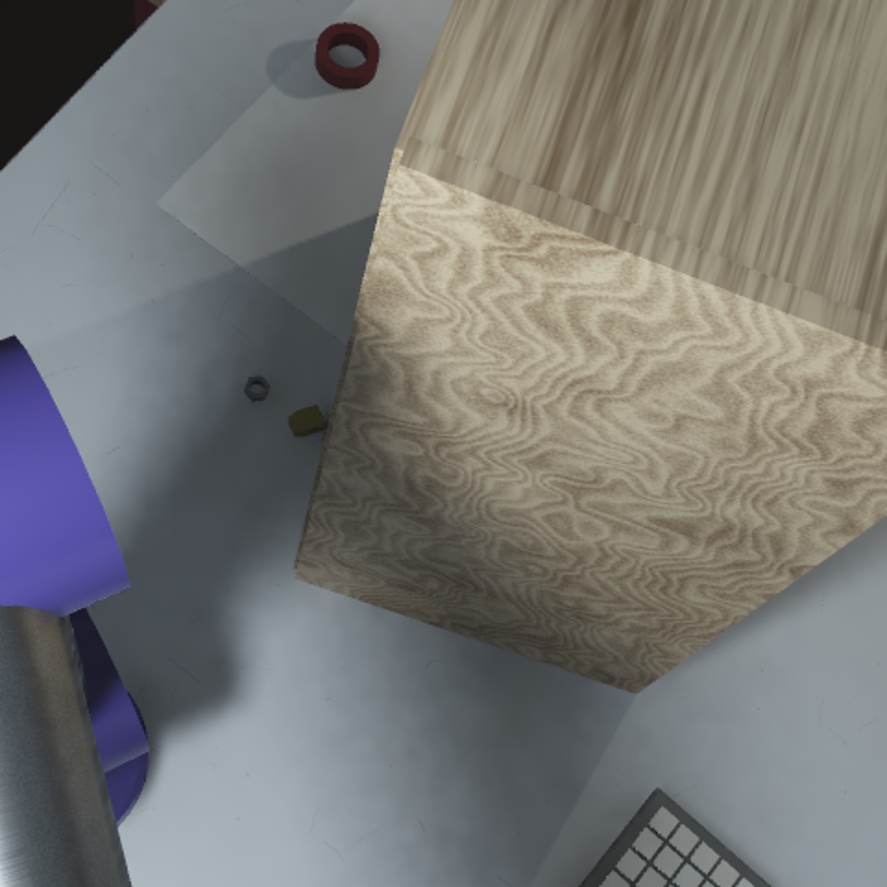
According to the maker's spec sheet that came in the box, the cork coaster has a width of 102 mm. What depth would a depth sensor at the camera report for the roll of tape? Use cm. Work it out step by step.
True size ≈ 4.6 cm
Edges: (317, 50), (377, 62)
Size in pixels = √((377 - 317)² + (62 - 50)²) = 61 px
Focal length ≈ 1620 px
Distance from the camera = focal length · true size / size in pixels = 1620 · 4.6 / 61 = 122.2 cm
